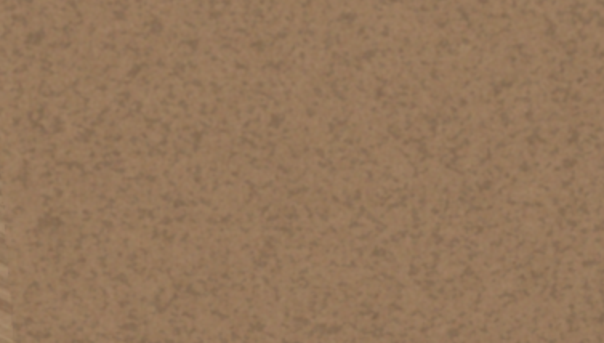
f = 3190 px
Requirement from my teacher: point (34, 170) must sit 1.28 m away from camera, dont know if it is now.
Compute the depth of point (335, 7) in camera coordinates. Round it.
Close to 0.43 m.
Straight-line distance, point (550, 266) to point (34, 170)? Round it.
0.07 m or so.
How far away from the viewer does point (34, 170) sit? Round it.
0.44 m, roughly.
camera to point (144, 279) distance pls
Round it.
Roughly 0.45 m.
